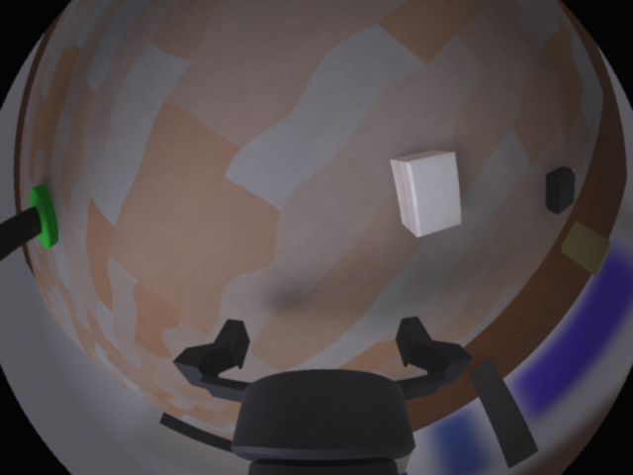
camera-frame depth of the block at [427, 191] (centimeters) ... 9
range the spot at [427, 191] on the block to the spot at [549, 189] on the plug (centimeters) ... 16
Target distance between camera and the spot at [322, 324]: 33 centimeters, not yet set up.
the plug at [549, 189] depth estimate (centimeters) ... 10
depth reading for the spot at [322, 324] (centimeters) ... 16
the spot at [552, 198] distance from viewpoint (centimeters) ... 10
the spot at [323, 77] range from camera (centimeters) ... 9
